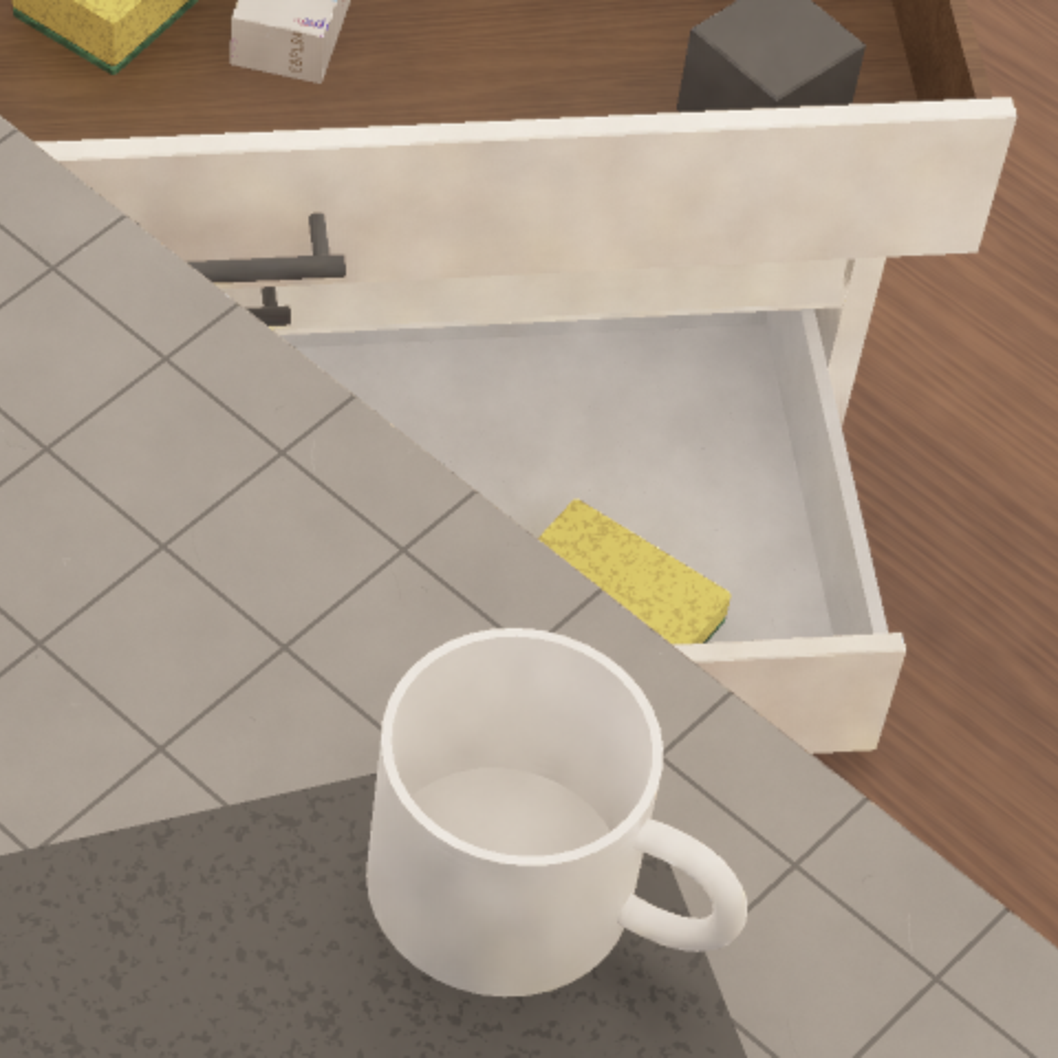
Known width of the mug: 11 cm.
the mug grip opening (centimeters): 11
